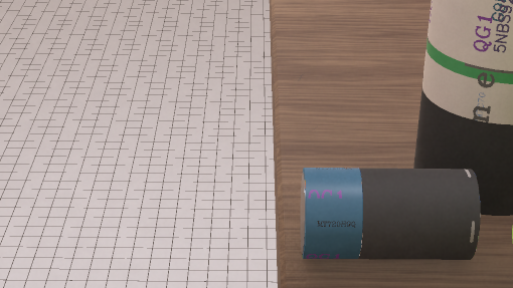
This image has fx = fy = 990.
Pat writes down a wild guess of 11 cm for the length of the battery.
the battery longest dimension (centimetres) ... 6
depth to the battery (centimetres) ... 34
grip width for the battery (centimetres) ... 3
